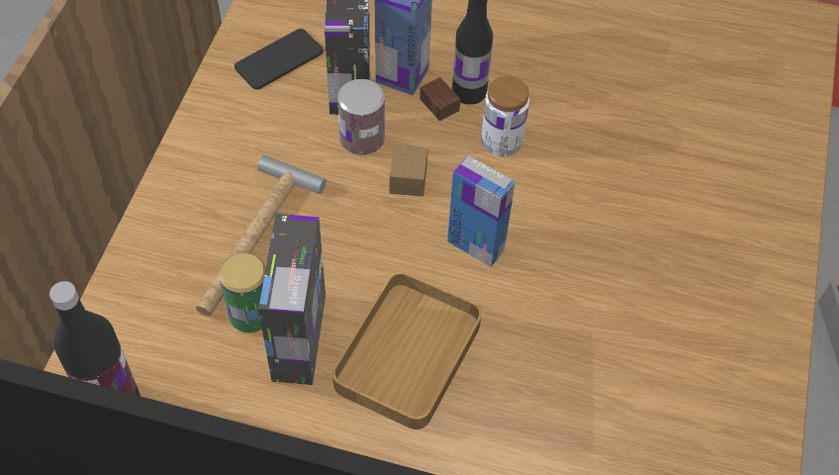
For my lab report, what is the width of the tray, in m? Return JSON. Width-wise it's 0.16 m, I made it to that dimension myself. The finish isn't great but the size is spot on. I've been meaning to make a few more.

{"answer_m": 0.16}

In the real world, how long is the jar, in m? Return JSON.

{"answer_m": 0.13}

